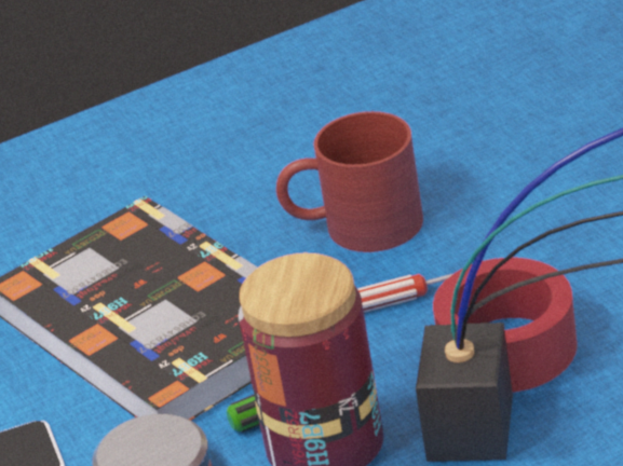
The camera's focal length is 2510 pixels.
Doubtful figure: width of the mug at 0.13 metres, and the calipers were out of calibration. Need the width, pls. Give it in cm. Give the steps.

Distance ≈ 204.4 cm
Endpoints: (276, 195), (416, 175)
Apparent size = √((416 − 276)² + (195 − 175)²) = 141 px
Real size = distance × apparent size / focal length = 204.4 × 141 / 2510 = 11.5 cm
